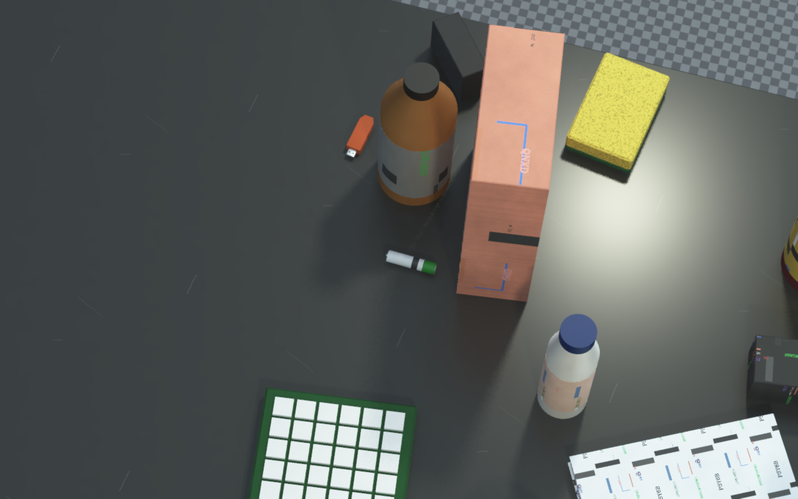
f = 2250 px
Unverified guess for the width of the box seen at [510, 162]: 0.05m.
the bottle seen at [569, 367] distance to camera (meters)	1.84
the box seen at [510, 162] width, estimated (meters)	0.06
